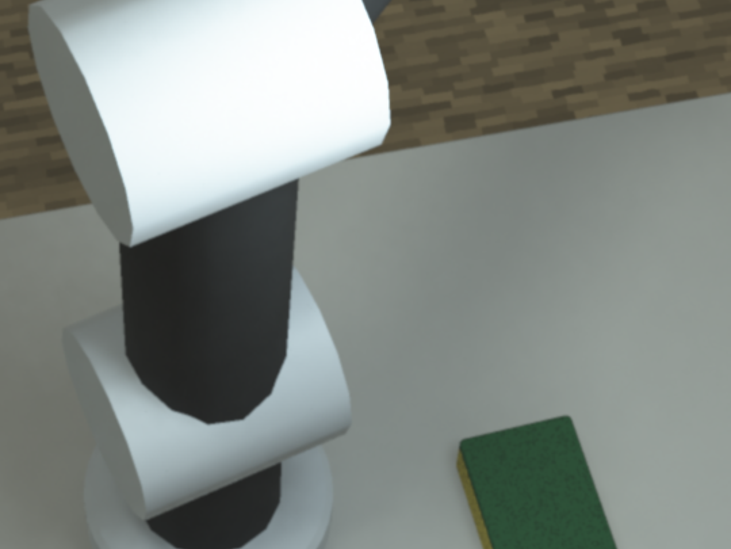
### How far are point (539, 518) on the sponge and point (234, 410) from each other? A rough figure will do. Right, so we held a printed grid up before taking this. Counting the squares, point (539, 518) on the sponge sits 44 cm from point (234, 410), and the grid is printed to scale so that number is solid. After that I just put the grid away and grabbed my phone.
44 cm

